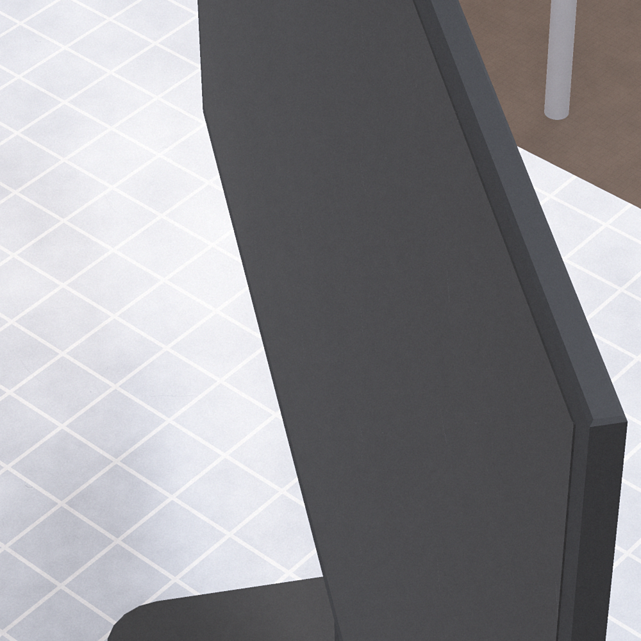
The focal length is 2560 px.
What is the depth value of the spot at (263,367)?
That's 126 cm.
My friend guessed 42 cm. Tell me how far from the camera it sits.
Roughly 126 cm.
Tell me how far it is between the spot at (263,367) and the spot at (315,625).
Around 18 cm, point to point.
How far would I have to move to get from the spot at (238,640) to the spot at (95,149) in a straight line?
Looks like 37 cm.
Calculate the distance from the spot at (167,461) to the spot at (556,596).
About 66 cm, straight-line.
